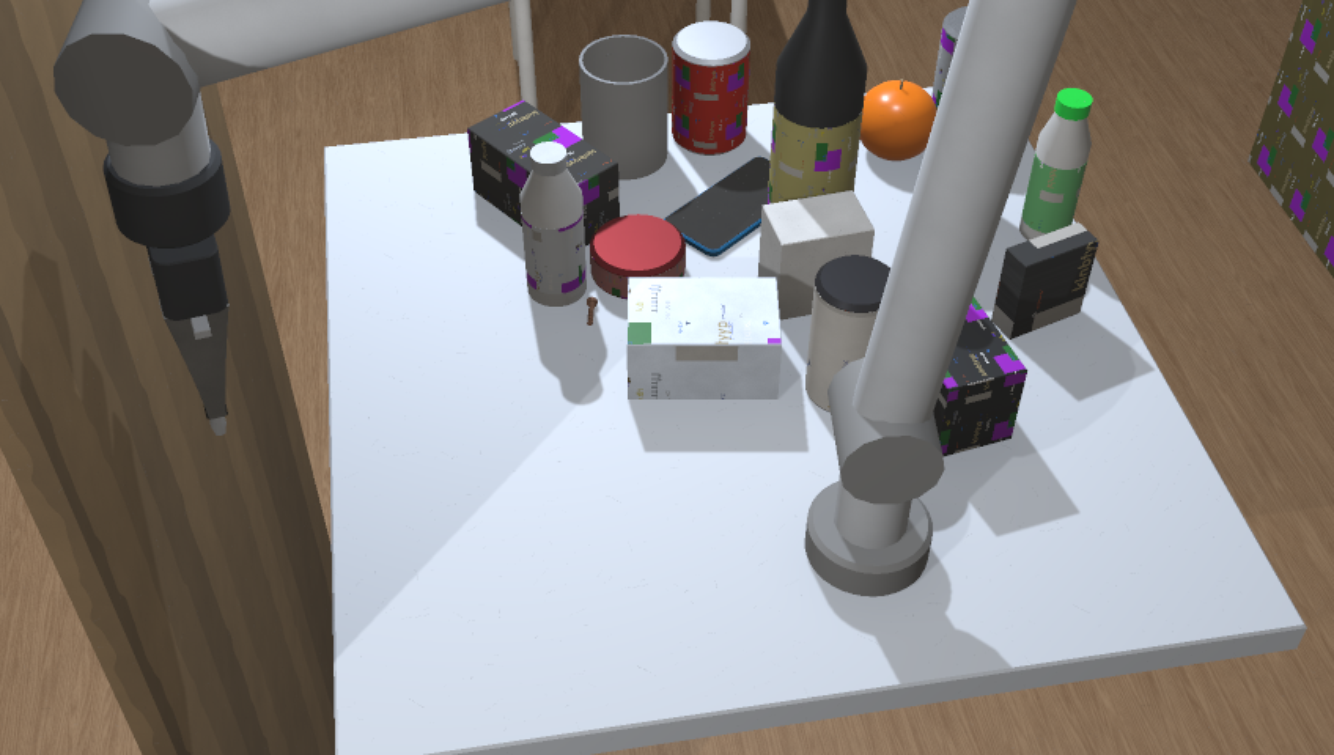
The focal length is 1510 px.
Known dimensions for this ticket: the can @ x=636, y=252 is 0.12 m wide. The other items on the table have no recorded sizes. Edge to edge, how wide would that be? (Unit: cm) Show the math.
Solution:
Actual size: about 12.0 cm (from the question)
Answer: 12.0 cm
